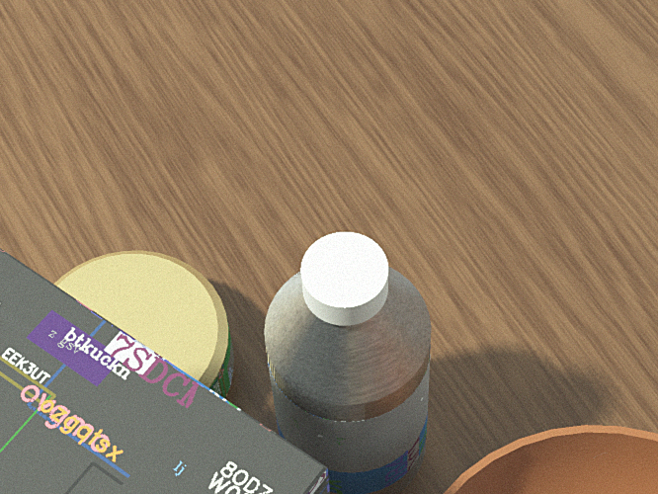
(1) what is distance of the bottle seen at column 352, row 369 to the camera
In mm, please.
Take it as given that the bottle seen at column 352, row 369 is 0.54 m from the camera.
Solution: 540 mm
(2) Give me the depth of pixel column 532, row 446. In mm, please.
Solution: 578 mm
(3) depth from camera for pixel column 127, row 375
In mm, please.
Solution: 425 mm
